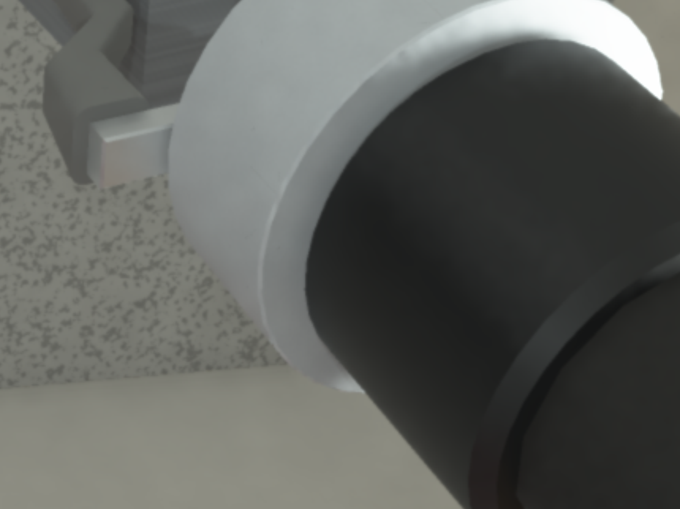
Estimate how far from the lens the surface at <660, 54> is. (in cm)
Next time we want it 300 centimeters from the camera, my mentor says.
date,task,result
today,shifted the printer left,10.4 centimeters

Estimated at 275.4 cm.

